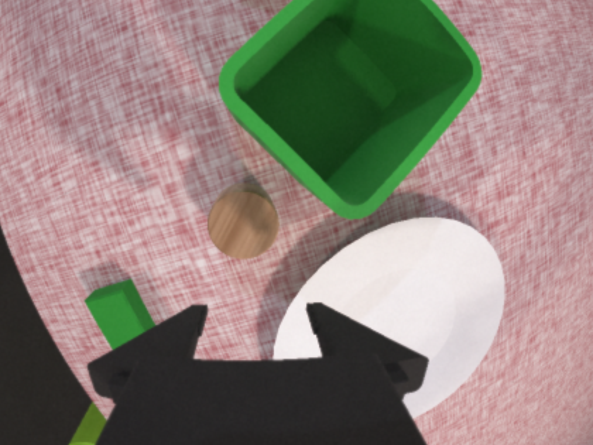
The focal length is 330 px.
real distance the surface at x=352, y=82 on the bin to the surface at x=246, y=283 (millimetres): 149
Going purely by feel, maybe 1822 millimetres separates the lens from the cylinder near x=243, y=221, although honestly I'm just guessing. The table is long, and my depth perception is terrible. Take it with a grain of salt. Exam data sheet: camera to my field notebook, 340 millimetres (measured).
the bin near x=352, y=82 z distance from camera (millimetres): 192
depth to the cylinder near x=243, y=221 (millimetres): 175
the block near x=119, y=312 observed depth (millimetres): 189
